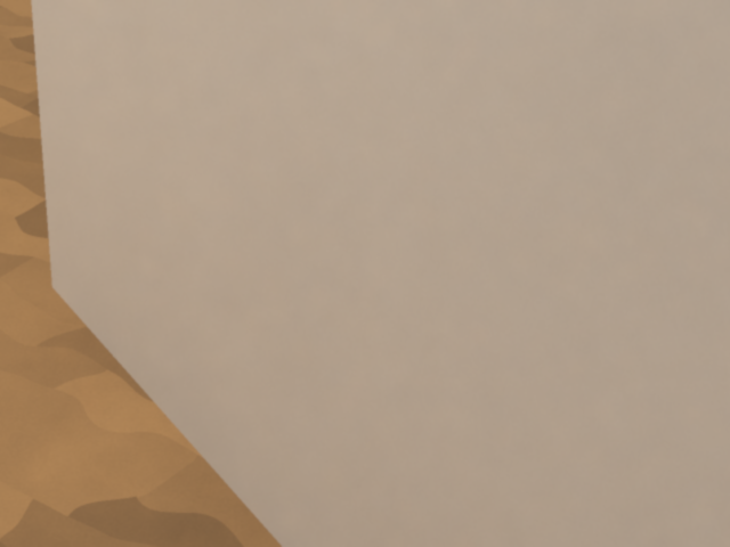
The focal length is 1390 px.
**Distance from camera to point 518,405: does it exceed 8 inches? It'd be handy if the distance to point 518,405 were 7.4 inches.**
yes

